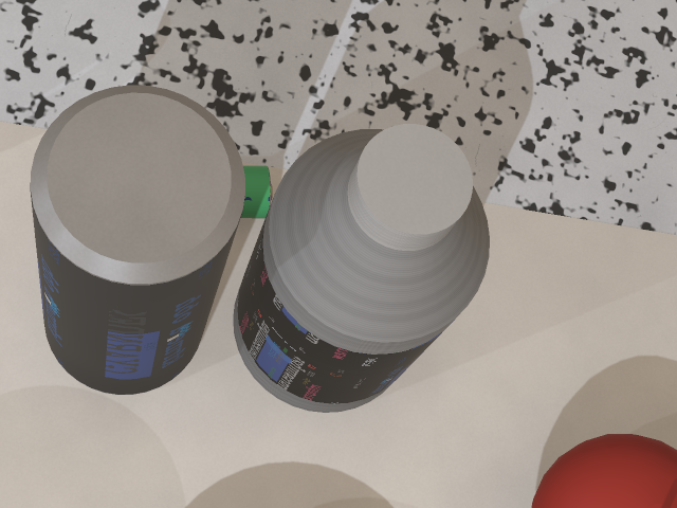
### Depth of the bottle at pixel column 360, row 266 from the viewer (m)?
roughly 0.354 metres

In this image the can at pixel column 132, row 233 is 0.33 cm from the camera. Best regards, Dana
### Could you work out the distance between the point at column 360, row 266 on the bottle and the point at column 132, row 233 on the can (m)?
roughly 0.063 metres

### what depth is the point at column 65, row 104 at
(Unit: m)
roughly 0.476 metres

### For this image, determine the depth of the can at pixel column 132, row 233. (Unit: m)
It looks closer to 0.325 metres, so I'd double-check that 0.33 cm.

